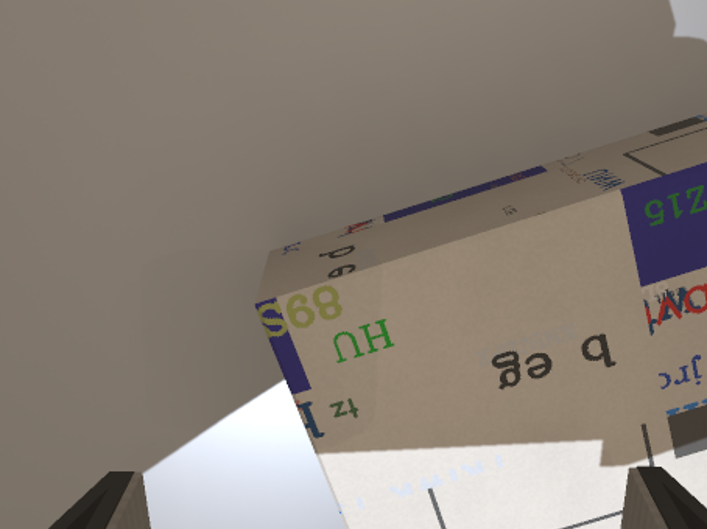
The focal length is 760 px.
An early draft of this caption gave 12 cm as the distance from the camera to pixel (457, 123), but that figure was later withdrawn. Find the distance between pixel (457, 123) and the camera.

roughly 15.4 cm

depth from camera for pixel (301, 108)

roughly 15.2 cm

